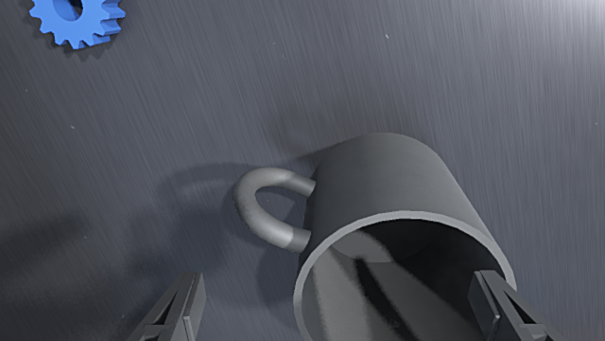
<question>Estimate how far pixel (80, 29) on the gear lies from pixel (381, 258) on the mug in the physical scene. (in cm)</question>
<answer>~20.3cm</answer>
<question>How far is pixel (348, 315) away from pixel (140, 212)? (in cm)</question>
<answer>~14.1cm</answer>
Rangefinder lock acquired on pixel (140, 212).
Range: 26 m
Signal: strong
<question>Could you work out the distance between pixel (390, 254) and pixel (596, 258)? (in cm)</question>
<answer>~12.1cm</answer>
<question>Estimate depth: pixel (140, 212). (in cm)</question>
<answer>I think there's been a mix-up: it looks like 25.9cm, not 26 m.</answer>
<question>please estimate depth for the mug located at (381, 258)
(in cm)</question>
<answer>~25.4cm</answer>
